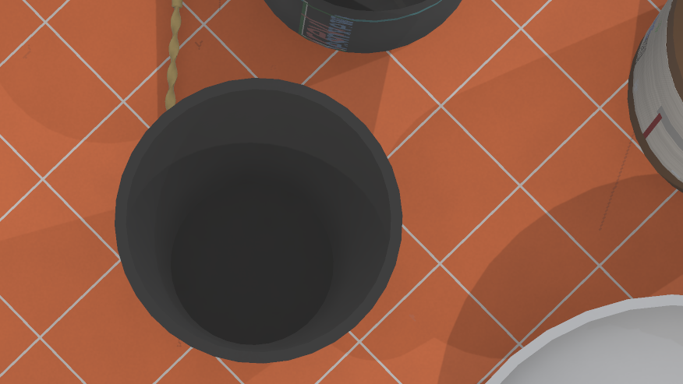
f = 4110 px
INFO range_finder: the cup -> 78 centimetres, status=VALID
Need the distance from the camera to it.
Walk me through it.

Distance ≈ 78.0 cm (given)
No estimate is needed, so the answer is 78.0 cm.
